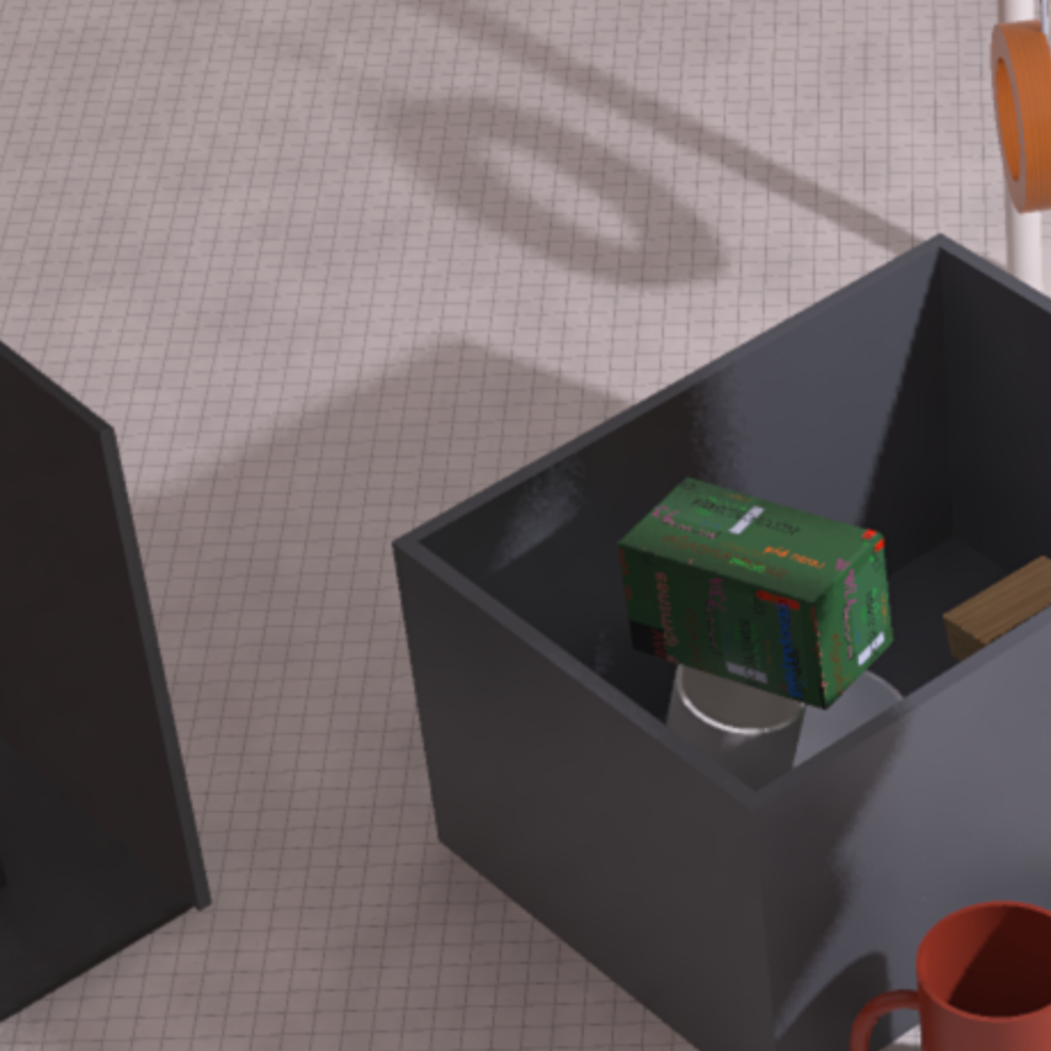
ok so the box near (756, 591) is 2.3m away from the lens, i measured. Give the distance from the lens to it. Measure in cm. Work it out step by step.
Distance from the camera ≈ 230.0 cm (your figure)
There's nothing to calculate: the depth is 230.0 cm.
